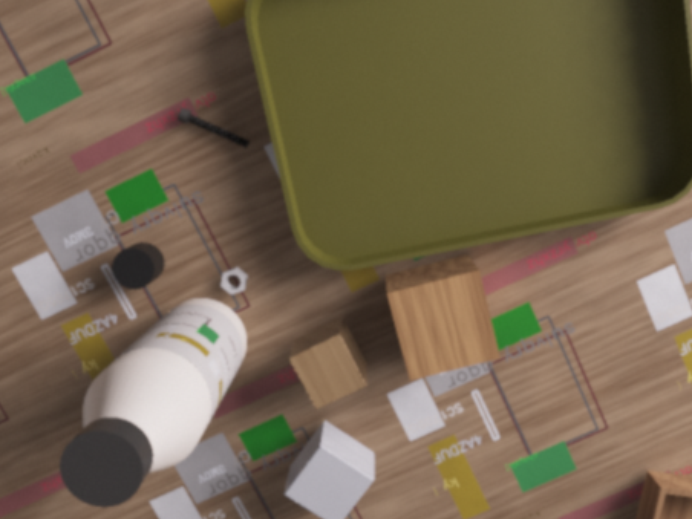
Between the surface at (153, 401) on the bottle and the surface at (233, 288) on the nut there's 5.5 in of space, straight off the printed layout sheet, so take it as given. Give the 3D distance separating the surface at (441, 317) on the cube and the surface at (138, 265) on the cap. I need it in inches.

Straight-line distance, the surface at (441, 317) on the cube to the surface at (138, 265) on the cap: 7 in.

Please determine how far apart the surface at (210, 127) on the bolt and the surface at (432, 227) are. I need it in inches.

The vector from the surface at (210, 127) on the bolt to the surface at (432, 227) has a length of 5.6 in.

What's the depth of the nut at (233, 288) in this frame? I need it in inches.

The distance between the lens and the nut at (233, 288) is 17.7 in.

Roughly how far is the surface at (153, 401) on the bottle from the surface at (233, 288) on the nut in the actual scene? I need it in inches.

From the surface at (153, 401) on the bottle to the surface at (233, 288) on the nut it is 5.5 in.

